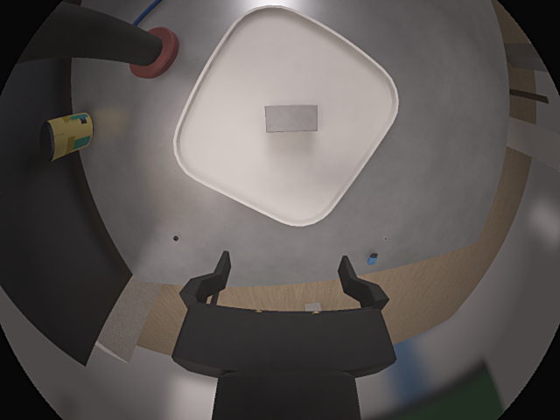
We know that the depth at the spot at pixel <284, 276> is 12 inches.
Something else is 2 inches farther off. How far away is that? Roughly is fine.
14 inches
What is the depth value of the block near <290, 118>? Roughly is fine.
7 inches
